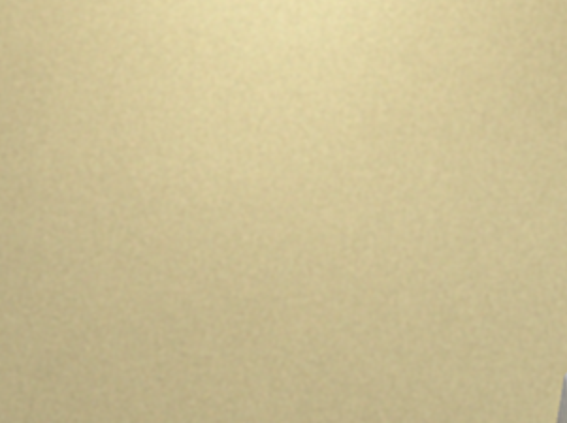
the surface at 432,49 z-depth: 187 mm
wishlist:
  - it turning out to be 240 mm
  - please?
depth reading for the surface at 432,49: 187 mm
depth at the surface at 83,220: 165 mm
